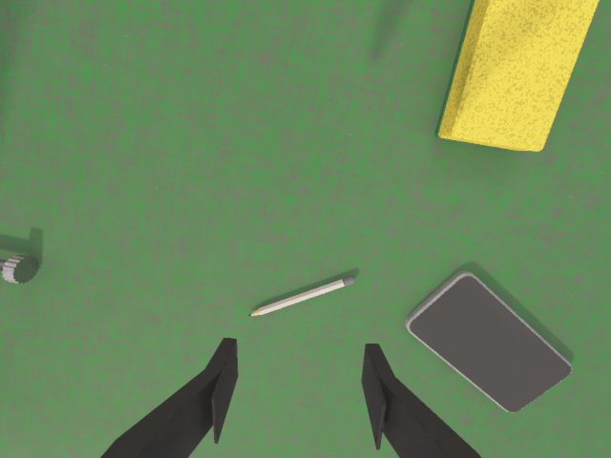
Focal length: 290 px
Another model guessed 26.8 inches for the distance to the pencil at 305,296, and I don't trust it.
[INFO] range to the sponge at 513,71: 7.2 inches
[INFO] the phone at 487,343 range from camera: 10.5 inches
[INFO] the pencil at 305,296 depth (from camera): 10.1 inches
